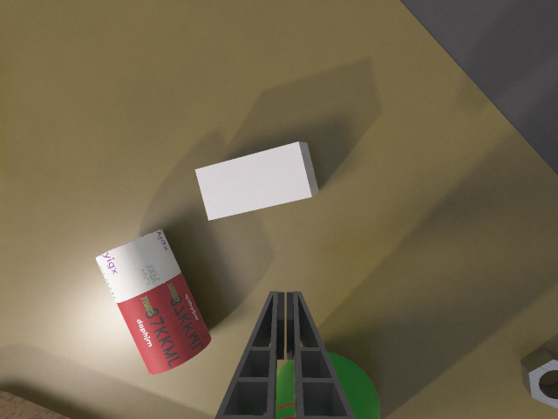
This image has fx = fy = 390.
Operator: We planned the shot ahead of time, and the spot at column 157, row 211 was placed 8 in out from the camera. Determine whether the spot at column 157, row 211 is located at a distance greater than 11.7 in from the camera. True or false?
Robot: false
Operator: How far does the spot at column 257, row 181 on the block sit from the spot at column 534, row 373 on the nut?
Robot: 5.5 in
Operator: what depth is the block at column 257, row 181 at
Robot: 6.5 in
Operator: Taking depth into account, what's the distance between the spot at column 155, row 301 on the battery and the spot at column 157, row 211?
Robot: 1.9 in
